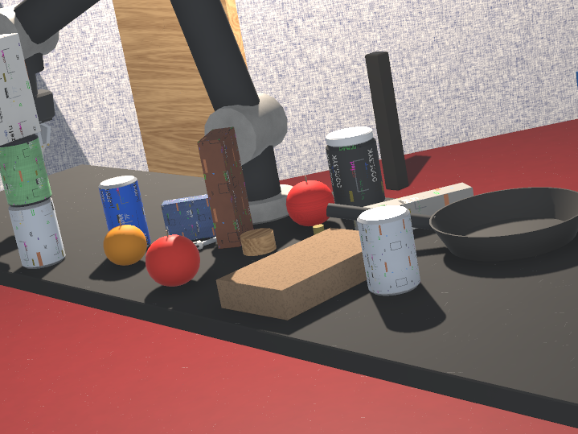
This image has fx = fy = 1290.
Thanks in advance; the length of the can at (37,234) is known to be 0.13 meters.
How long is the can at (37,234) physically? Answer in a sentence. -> That's given as 0.13 meters.
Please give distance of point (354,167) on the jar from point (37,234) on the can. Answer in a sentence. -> I get 0.66 meters.
